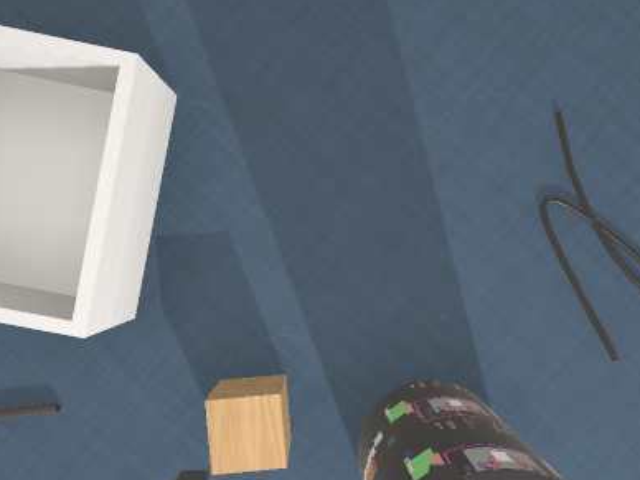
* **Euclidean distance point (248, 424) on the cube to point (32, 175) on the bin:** 163 mm
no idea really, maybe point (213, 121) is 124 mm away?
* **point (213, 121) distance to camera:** 254 mm
